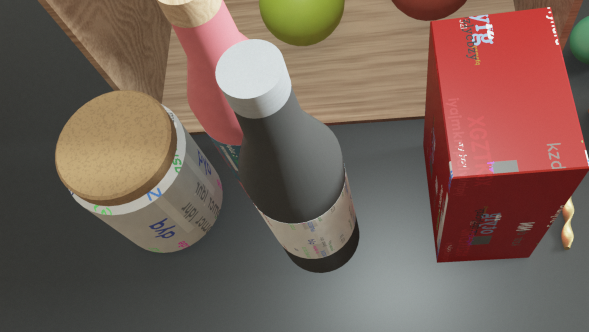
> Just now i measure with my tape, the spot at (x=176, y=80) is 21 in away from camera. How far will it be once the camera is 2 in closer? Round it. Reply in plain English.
That comes to 19 in.
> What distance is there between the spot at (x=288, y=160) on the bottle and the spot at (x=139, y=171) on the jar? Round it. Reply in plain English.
It comes to 5 in.
